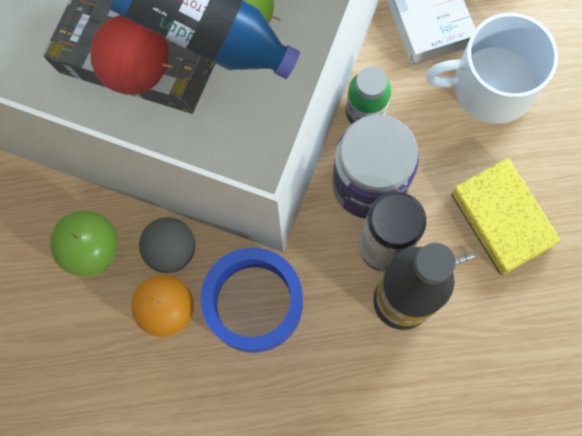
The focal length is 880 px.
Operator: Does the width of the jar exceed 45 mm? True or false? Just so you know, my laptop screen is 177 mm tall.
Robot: True.
